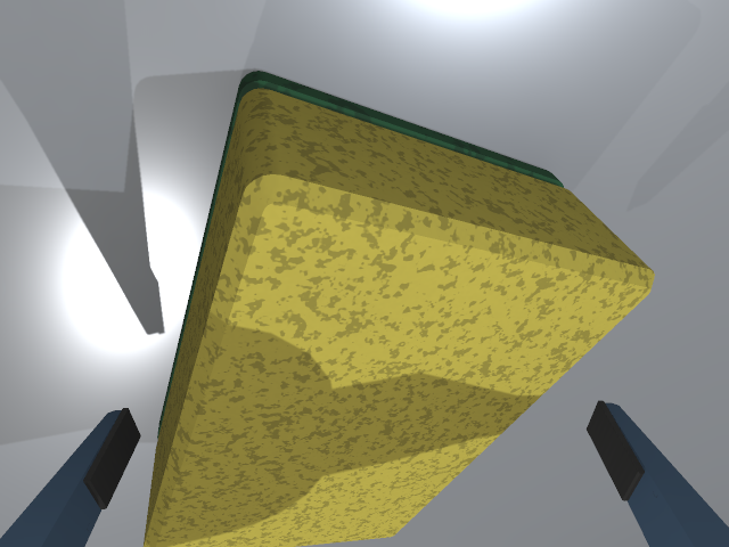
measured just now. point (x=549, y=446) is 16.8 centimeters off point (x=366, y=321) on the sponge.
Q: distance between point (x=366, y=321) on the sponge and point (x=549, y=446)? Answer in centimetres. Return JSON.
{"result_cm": 16.8}

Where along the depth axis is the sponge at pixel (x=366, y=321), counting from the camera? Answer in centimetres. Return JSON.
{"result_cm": 5.8}

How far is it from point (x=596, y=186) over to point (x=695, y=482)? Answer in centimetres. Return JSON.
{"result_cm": 29.4}

